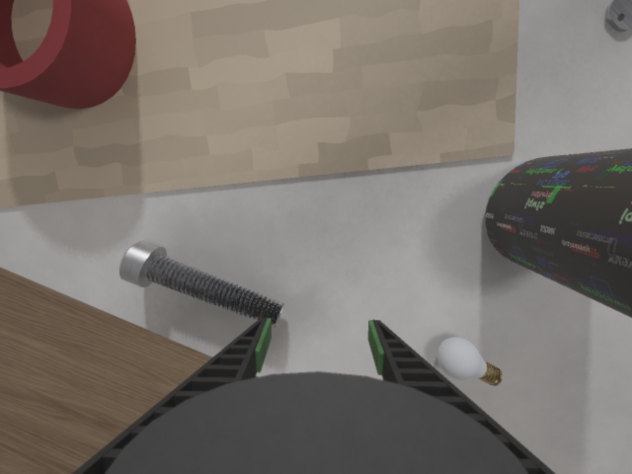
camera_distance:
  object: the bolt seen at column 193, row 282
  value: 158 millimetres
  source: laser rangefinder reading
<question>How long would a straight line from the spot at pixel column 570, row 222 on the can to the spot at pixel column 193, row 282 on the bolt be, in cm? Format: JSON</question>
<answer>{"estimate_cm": 16.9}</answer>
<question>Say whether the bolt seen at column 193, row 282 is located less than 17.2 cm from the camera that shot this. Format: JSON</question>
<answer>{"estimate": true}</answer>
